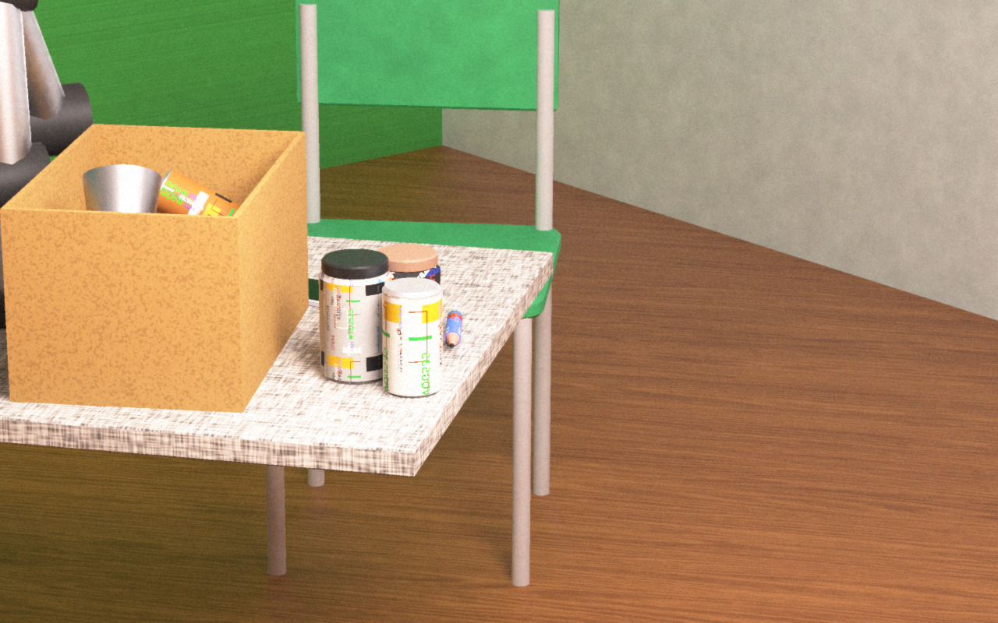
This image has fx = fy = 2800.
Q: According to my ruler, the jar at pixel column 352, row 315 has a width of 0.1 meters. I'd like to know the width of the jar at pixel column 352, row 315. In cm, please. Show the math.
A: Actual span = 10.0 cm, as given
Answer: 10.0 cm
